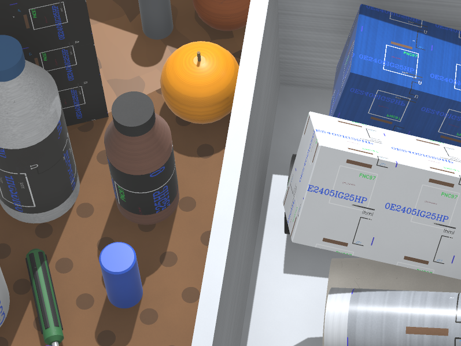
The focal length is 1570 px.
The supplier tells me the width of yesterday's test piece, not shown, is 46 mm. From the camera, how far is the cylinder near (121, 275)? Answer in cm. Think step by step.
Real span ≈ 2.6 cm
Edge pixels: (104, 278), (139, 271)
Apparent span = √((139 - 104)² + (278 - 271)²) = 36 px
Distance from the camera = focal length × real span / apparent span = 1570 × 2.6 / 36 = 113.4 cm
